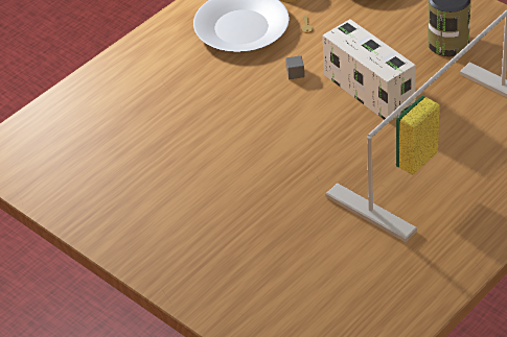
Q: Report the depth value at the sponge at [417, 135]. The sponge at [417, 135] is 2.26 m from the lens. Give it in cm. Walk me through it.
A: Depth ≈ 226.0 cm (as stated)
There's nothing to calculate: the depth is 226.0 cm.
